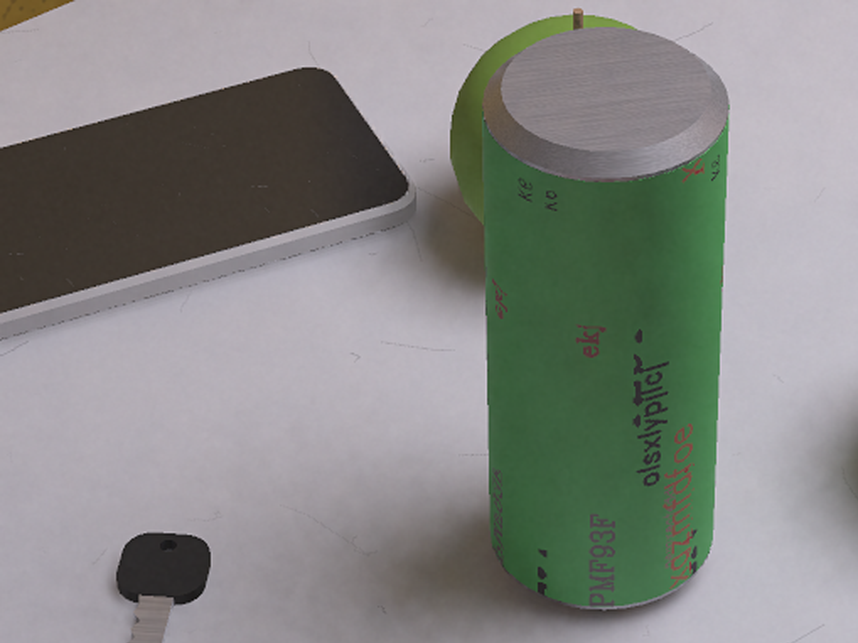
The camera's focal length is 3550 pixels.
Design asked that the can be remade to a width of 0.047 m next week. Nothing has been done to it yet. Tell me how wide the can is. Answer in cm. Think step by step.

Depth ≈ 78.7 cm
Endpoints: (486, 318), (720, 318)
Size in pixels = 720 - 486 = 234 px
True size = depth × size in pixels / focal length = 78.7 × 234 / 3550 = 5.2 cm
